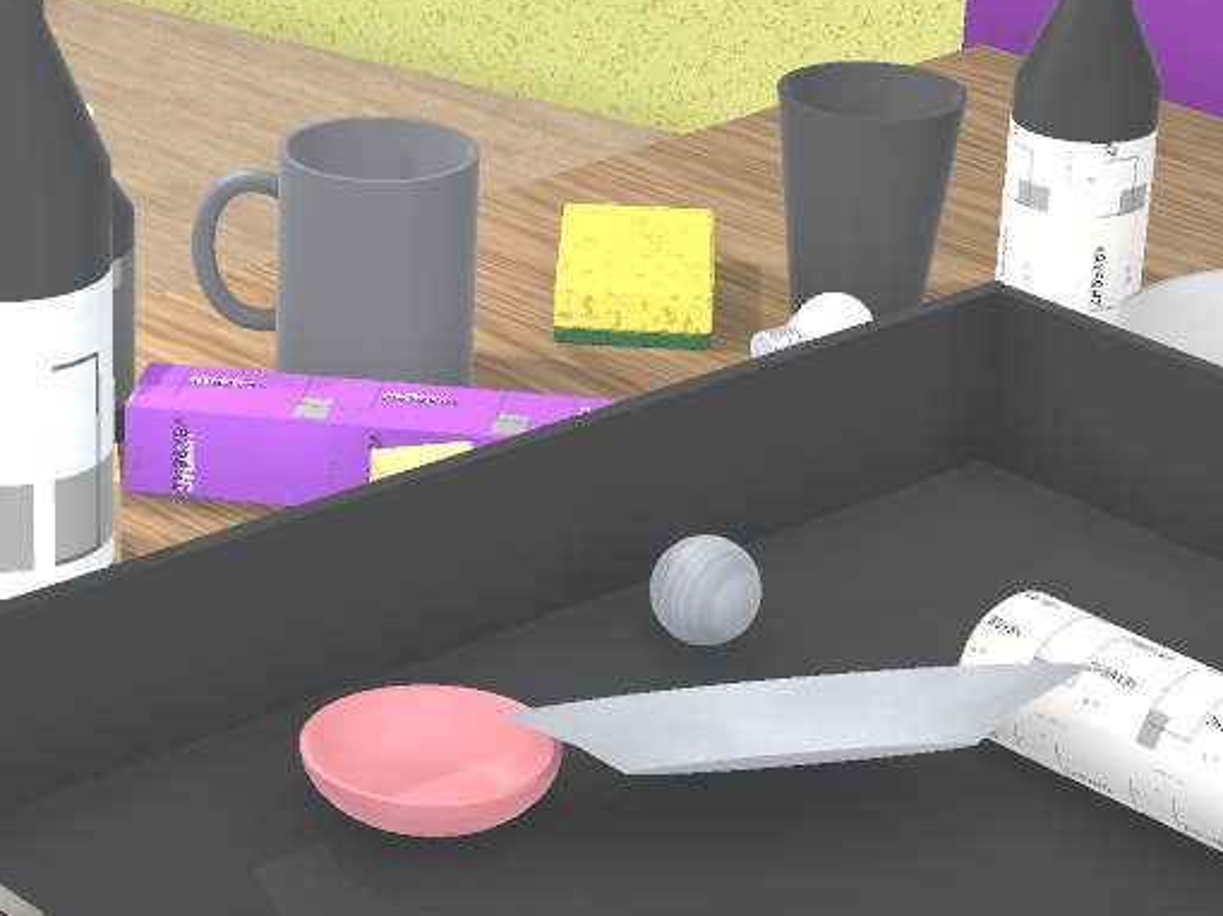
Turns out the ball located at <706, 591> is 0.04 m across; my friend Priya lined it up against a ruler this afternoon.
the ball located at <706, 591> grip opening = 0.04 m.
